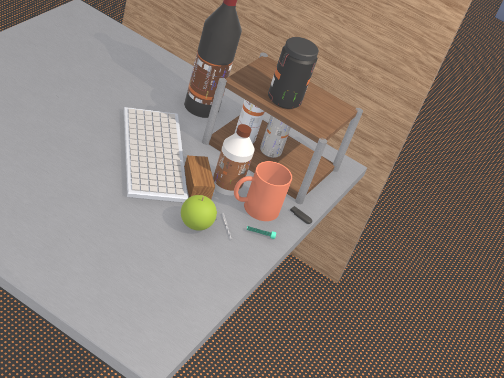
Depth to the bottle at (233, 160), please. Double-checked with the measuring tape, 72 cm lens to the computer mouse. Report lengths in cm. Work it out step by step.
True size ≈ 6.7 cm
Endpoints: (220, 154), (249, 164)
Size in pixels = √((249 - 220)² + (164 - 154)²) = 31 px
Focal length ≈ 850 px
Distance from the camera = focal length × true size / size in pixels = 850 × 6.7 / 31 = 183.7 cm
